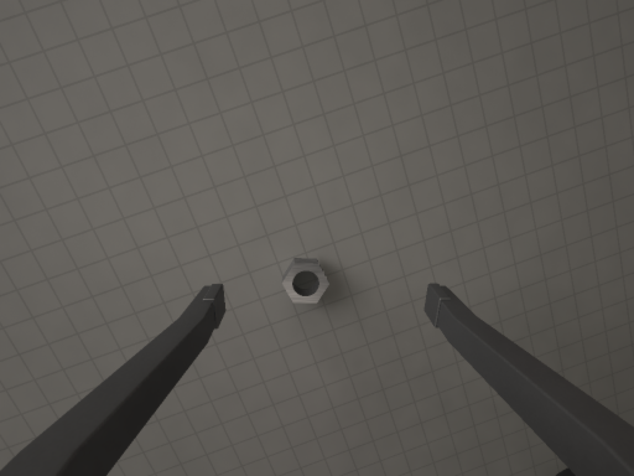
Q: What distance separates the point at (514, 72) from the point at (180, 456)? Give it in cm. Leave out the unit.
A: 34.2
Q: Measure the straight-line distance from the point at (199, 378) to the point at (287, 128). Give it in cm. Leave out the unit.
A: 17.6
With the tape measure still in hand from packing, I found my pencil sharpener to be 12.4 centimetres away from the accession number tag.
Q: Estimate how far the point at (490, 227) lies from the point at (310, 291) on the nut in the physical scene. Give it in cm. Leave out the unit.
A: 13
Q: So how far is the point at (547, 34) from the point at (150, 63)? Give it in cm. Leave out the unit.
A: 23.8
